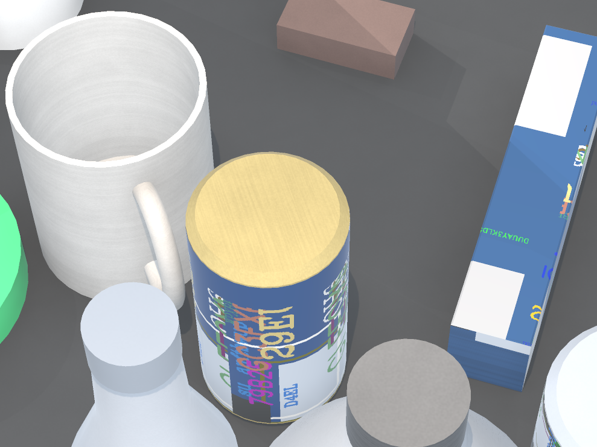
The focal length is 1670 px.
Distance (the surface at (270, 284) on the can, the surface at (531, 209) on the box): 6.5 inches
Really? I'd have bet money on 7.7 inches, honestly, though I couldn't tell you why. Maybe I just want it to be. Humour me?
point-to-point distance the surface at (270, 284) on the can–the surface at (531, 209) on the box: 6.5 inches
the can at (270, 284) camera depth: 25.6 inches
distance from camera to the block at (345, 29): 33.7 inches
